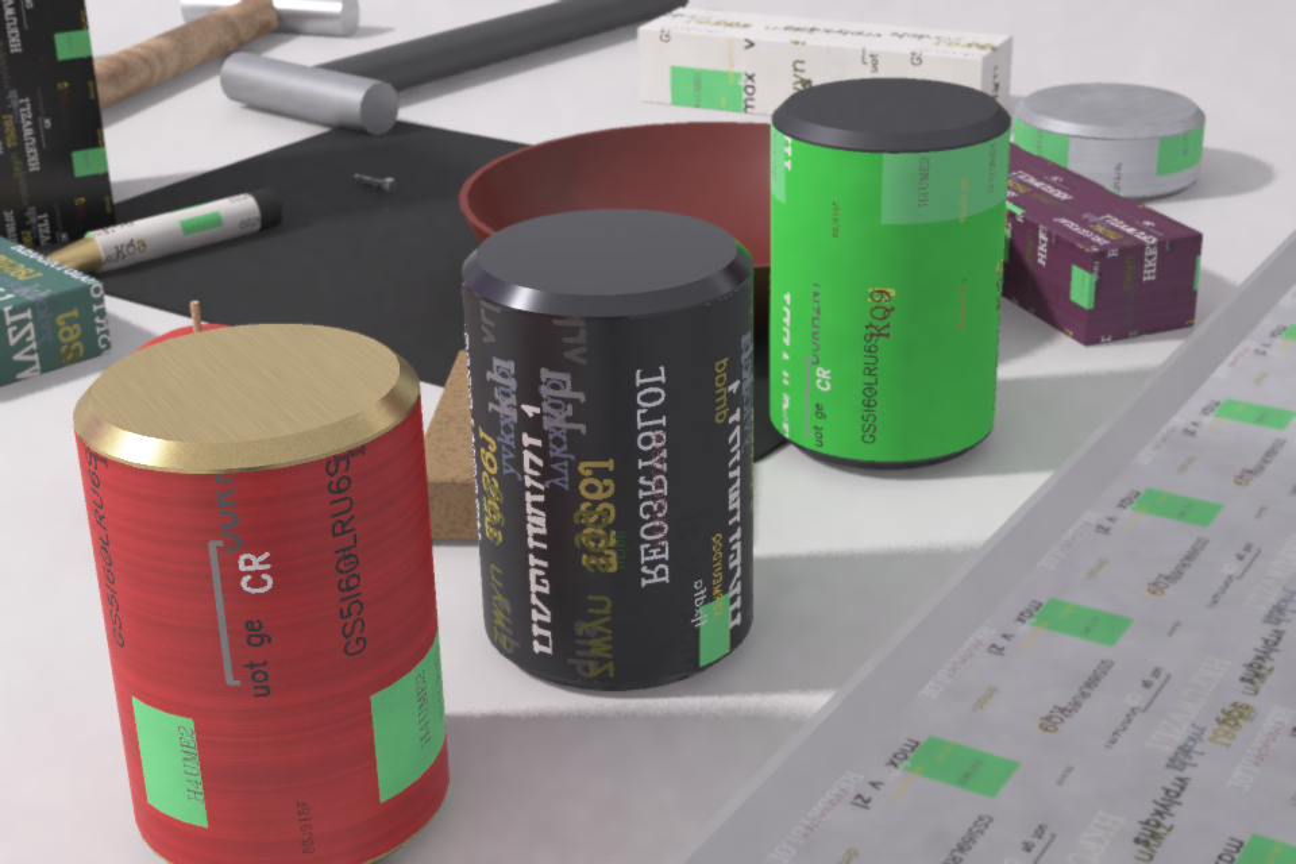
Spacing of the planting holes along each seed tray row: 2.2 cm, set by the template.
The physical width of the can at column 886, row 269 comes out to 7.2 cm.
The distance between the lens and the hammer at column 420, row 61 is 106.2 cm.
